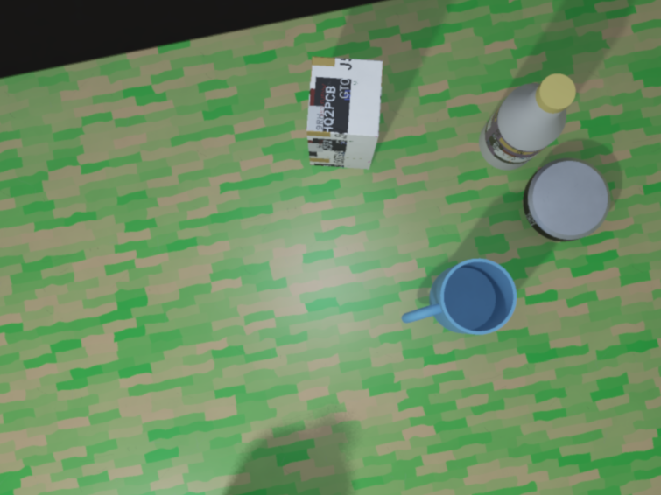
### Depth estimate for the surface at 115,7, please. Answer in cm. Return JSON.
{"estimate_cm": 166.6}

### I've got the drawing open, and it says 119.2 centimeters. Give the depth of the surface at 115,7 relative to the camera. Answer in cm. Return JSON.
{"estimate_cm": 119.2}

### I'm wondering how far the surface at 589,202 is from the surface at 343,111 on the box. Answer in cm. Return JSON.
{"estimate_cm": 21.7}

